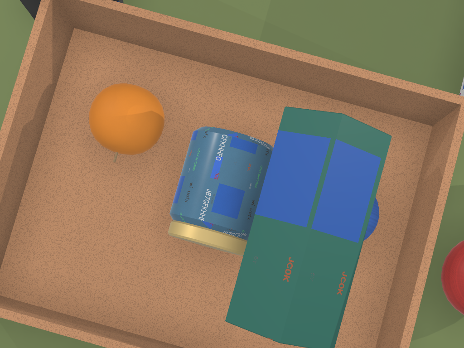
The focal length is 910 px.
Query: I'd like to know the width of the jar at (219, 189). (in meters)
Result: 0.078
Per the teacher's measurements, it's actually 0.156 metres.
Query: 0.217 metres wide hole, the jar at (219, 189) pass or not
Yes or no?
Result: Yes.
